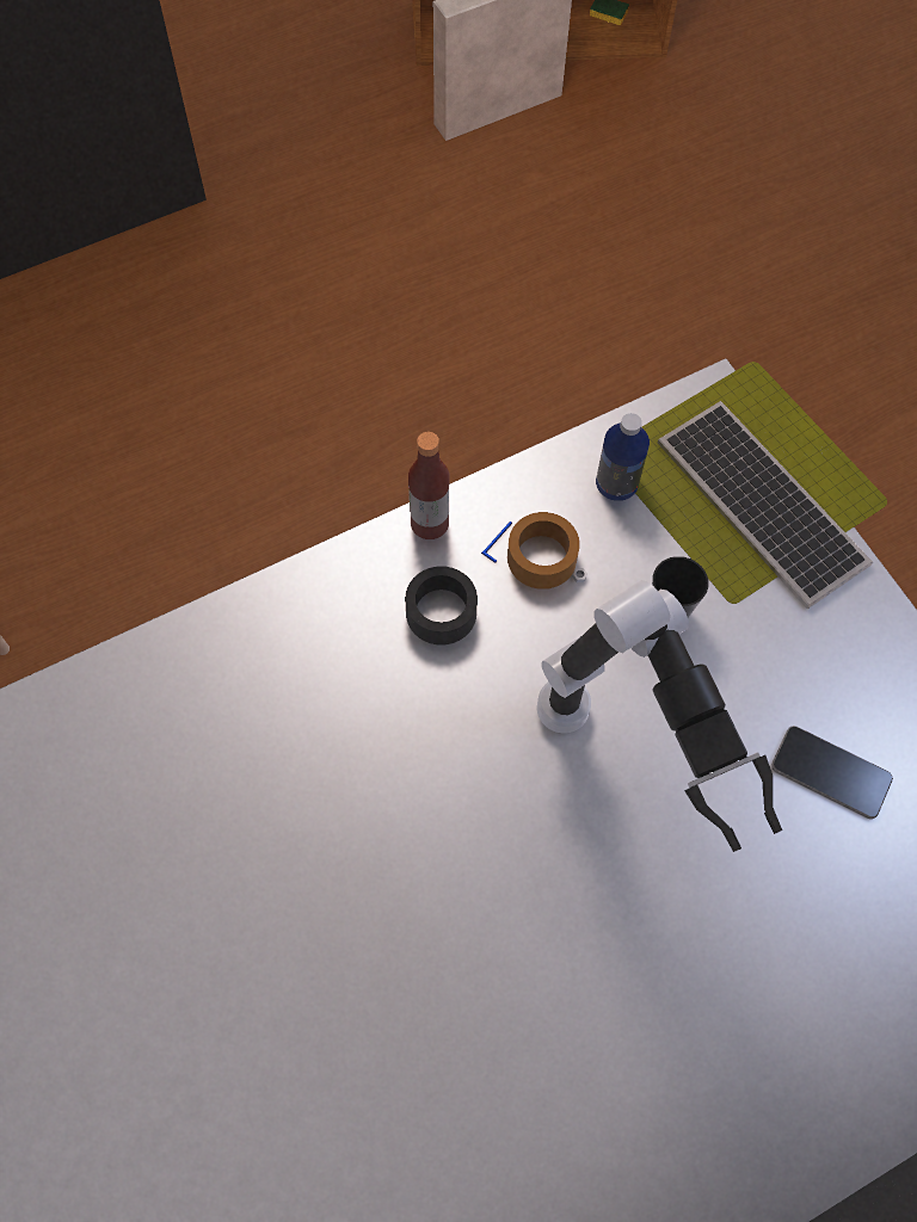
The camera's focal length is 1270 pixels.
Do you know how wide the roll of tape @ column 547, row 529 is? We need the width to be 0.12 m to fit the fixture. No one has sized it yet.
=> approx. 0.1 m
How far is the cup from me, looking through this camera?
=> approx. 1.87 m
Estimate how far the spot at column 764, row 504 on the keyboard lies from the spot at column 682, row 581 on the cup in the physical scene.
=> approx. 0.21 m
